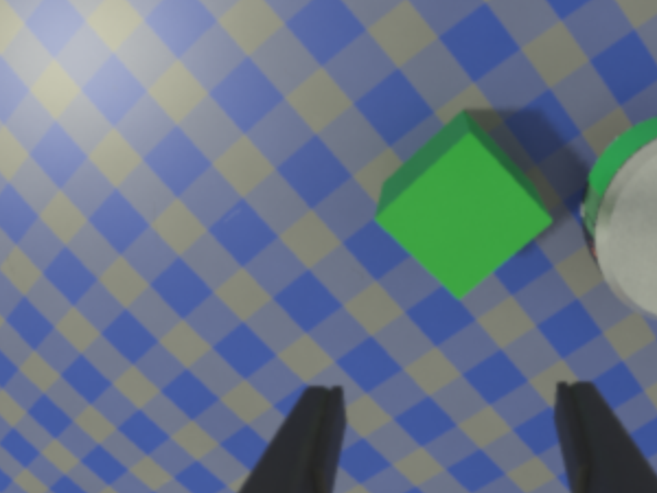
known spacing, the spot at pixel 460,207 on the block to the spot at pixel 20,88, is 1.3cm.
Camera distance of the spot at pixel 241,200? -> 28.6cm
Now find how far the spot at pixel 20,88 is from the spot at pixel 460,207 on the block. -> I think there's been a mix-up: it looks like 20.9cm, not 1.3cm.
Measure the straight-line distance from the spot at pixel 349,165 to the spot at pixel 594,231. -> 10.4cm
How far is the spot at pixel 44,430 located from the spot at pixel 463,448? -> 24.5cm
